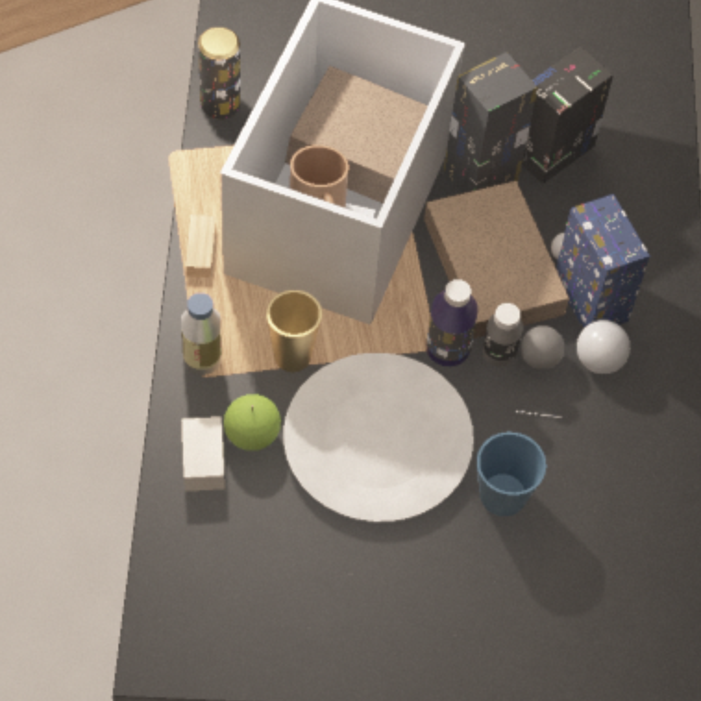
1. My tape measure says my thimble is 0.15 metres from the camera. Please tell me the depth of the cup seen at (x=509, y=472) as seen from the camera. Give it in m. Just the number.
2.26
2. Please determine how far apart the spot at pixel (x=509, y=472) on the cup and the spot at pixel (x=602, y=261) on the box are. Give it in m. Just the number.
0.28
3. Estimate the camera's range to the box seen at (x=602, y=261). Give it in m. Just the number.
2.26
